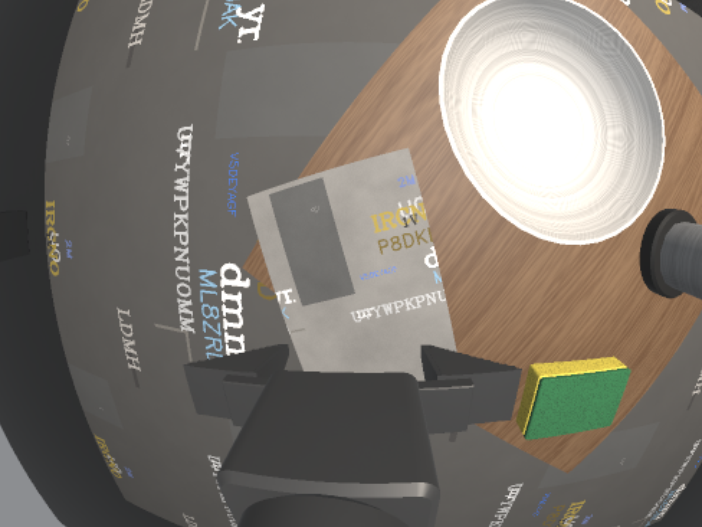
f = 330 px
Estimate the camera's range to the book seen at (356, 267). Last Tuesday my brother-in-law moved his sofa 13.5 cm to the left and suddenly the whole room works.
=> 24.9 cm.
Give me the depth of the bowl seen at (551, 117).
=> 21.4 cm.
